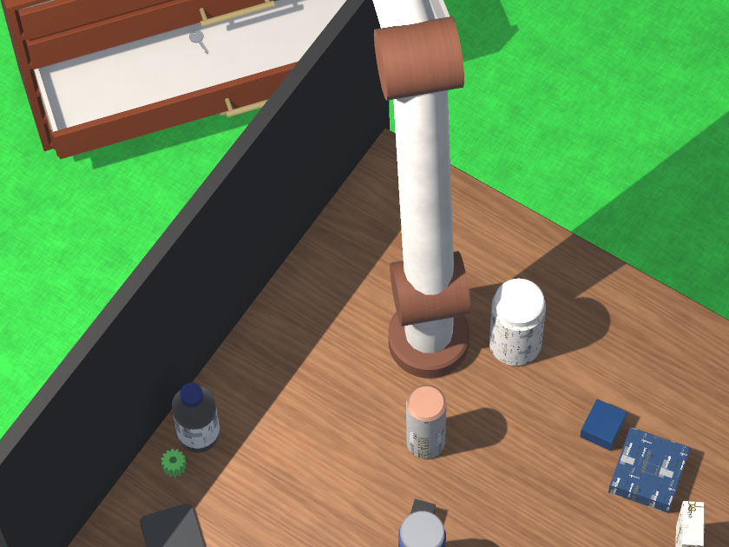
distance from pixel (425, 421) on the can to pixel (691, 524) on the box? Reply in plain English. roughly 0.37m
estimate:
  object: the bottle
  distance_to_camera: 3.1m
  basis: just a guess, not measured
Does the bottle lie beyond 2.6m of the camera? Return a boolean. True
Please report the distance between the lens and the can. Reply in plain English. Somewhere near 3.16m.
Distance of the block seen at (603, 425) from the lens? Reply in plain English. It's roughly 3.26m from the lens.
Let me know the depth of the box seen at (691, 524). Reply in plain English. It's roughly 3.11m from the lens.
